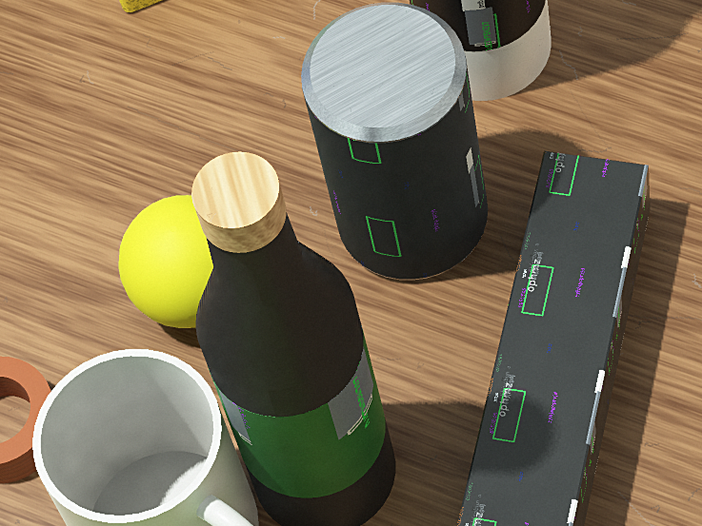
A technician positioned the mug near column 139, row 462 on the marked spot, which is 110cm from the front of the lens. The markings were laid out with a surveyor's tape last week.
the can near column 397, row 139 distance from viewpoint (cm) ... 103
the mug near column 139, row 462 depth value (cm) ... 110
